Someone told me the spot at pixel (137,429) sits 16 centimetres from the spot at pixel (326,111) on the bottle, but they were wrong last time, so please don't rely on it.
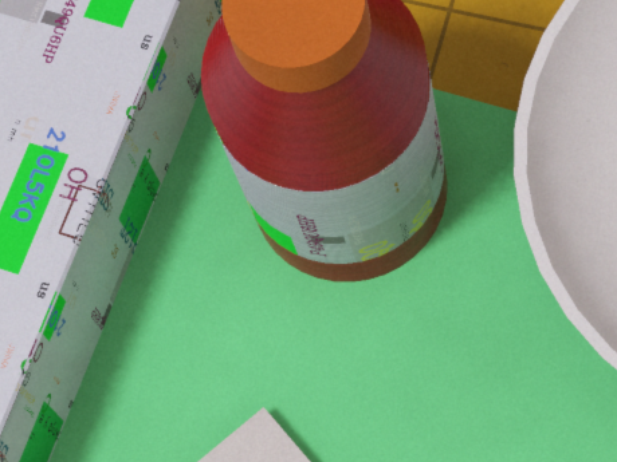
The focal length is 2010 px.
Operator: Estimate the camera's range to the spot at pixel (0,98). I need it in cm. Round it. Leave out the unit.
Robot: 49
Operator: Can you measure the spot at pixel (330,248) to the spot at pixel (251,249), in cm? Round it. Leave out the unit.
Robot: 4
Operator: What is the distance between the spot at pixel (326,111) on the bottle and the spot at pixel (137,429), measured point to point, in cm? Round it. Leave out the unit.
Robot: 12
